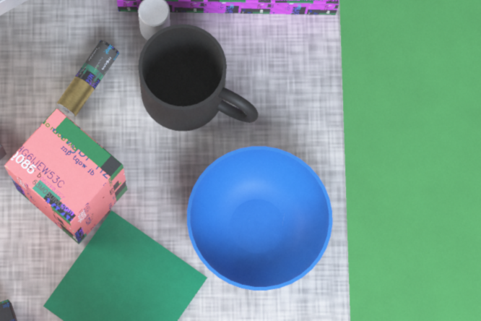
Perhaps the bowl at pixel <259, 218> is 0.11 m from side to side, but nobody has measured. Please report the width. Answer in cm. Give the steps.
Depth ≈ 148.2 cm
Endpoints: (187, 218), (331, 218)
Span in pixels = 331 - 187 = 144 px
Focal length ≈ 1730 px
Actual span = depth * span in pixels / focal length = 148.2 * 144 / 1730 = 12.3 cm
